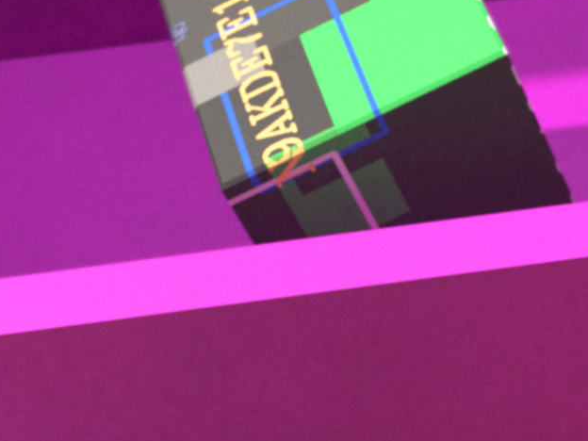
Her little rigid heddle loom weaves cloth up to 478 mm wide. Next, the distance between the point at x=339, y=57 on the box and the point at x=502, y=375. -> approx 69 mm
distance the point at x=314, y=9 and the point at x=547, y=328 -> About 83 mm.
